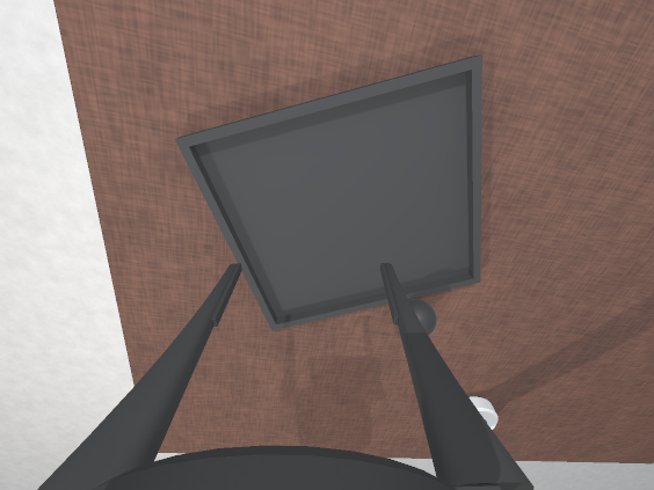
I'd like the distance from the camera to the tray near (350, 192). 265 millimeters.
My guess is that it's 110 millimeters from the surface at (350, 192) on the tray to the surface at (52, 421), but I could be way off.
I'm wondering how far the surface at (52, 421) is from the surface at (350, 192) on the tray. 2652 millimeters.
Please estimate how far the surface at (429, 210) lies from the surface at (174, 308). 288 millimeters.
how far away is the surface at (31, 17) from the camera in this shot 920 millimeters.
